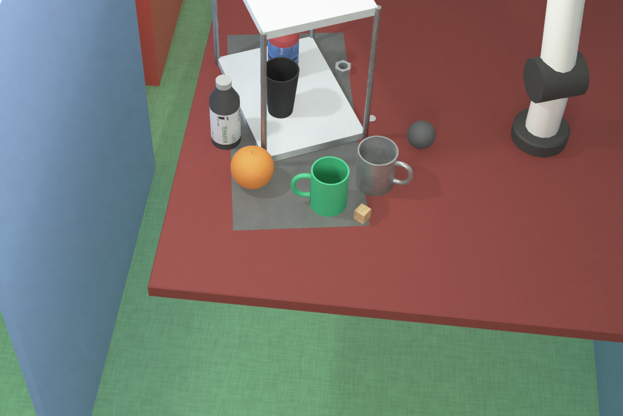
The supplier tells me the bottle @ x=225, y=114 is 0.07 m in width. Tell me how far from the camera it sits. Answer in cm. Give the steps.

Actual size ≈ 7.0 cm (from the question)
Endpoints: (209, 112), (240, 111)
Size in pixels = √((240 - 209)² + (112 - 111)²) = 31 px
Focal length ≈ 1060 px
Distance = focal length · actual size / size in pixels = 1060 · 7.0 / 31 = 239.4 cm
